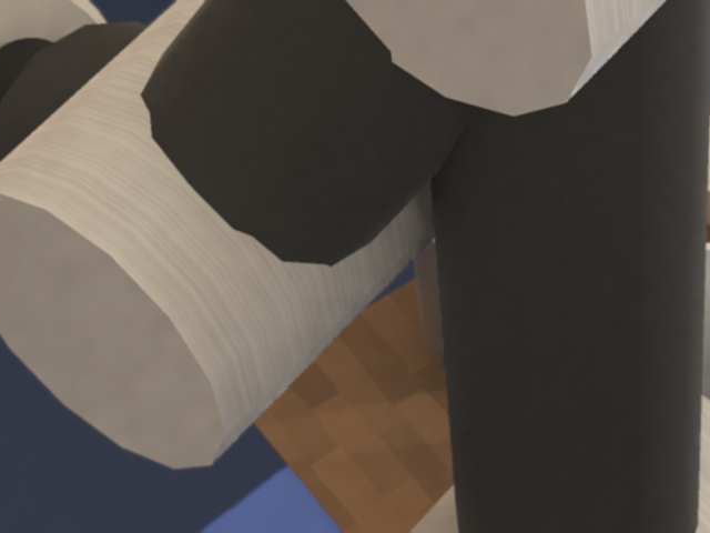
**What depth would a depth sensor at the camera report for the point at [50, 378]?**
95.2cm

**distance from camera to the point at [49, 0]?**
103.5cm

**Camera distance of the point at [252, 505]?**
123cm

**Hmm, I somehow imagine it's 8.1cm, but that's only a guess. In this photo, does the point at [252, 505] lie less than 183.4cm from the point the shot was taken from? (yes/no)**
yes

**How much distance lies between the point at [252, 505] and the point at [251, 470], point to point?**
80cm

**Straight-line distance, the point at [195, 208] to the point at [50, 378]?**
10.1cm

